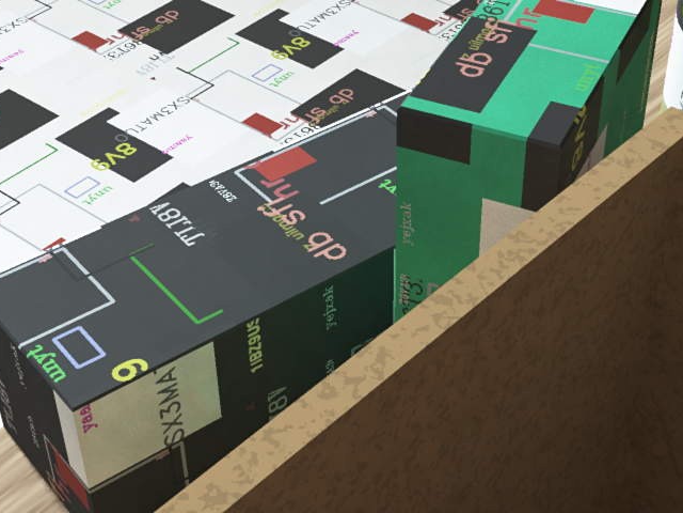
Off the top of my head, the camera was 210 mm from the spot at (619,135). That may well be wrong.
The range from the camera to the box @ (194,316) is 421 mm.
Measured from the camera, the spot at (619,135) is 372 mm away.
